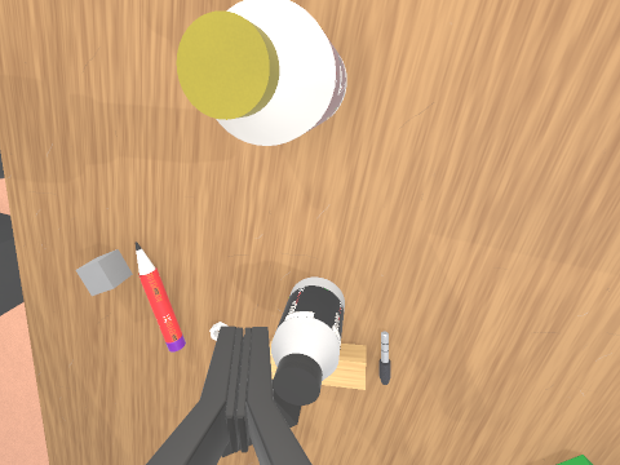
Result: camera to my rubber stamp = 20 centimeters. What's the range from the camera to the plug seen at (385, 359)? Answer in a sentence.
The z-distance from the camera to the plug seen at (385, 359) is 31.3 centimeters.

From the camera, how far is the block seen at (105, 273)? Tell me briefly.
The block seen at (105, 273) sits 30.3 centimeters from the camera.

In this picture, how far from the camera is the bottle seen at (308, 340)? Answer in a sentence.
The bottle seen at (308, 340) is at a depth of 23.3 centimeters.

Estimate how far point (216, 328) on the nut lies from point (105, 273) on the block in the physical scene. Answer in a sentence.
The 3D distance between point (105, 273) on the block and point (216, 328) on the nut comes to 11.3 centimeters.

